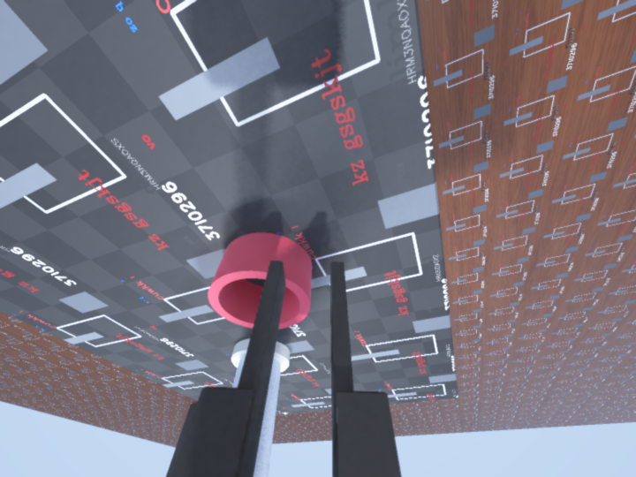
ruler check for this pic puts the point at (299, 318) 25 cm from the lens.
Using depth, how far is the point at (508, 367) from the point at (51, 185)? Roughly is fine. 272 cm
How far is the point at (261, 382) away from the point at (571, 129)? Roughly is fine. 116 cm
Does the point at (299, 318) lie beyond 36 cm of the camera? No
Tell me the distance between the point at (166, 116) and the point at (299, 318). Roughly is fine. 20 cm
